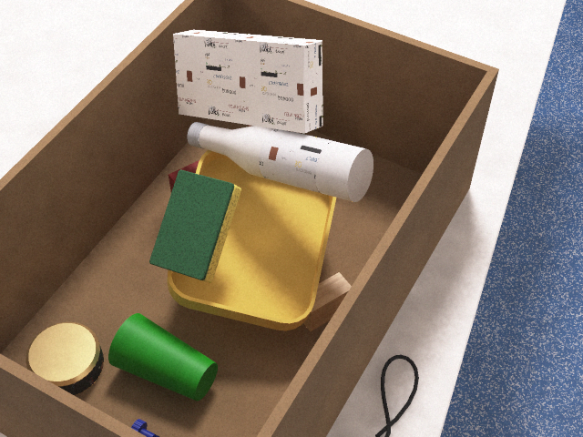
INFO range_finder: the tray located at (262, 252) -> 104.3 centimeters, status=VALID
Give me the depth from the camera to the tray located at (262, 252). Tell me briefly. The stated value is 104.3 centimeters.
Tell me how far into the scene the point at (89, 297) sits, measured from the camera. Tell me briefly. Depth: 109 centimeters.
